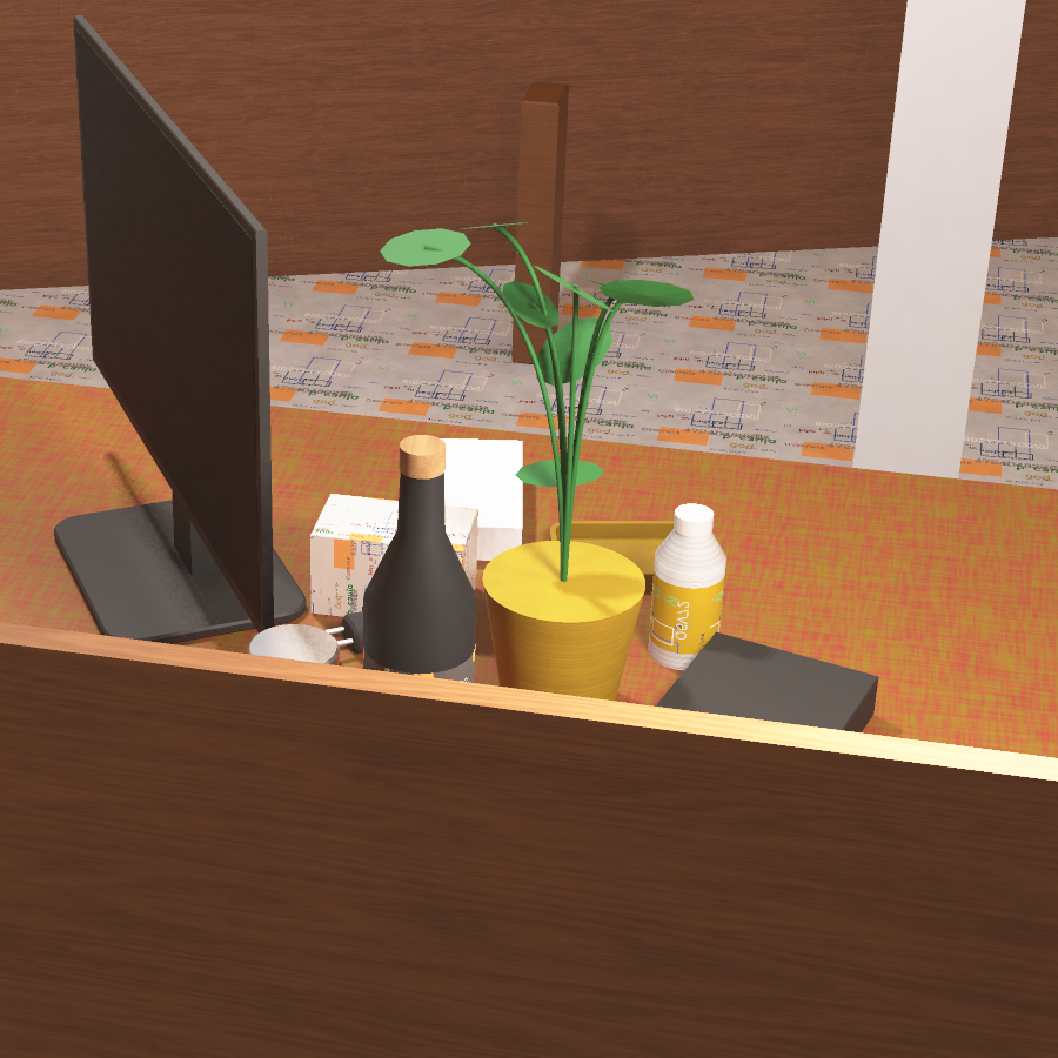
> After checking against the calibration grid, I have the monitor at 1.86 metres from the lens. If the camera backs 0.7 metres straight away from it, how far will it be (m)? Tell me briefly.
It works out to 2.56 metres.
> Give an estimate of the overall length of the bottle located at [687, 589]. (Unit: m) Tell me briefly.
0.13 metres end to end.
